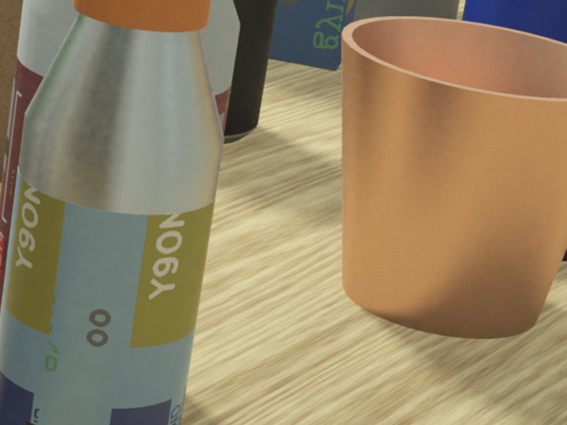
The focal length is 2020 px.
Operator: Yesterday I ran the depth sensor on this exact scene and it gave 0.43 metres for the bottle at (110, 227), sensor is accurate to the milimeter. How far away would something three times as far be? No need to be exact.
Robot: 1.29 metres
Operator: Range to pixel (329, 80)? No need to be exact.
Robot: approx. 0.86 metres
